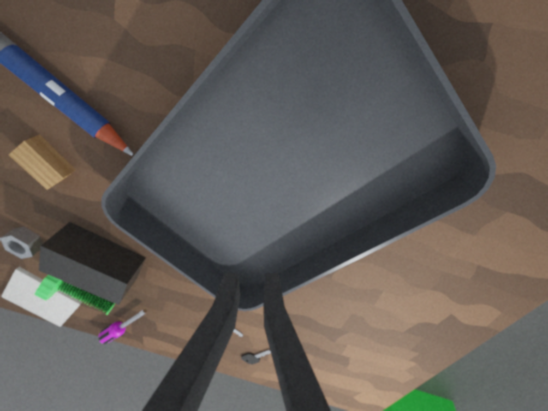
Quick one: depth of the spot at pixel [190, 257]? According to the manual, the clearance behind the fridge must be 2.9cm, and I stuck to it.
approximately 29.7cm
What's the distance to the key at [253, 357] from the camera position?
approximately 41.7cm
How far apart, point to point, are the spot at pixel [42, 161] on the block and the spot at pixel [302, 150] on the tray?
approximately 22.9cm
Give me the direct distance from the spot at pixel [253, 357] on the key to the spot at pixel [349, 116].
approximately 36.8cm
